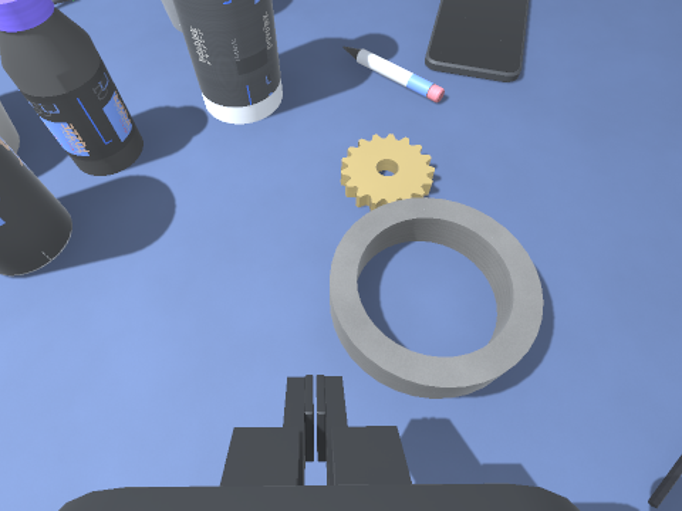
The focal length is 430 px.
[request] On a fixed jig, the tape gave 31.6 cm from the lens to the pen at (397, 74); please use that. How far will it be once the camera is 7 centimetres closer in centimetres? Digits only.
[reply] 24.6
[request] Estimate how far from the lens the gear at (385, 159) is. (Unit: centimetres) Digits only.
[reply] 27.3
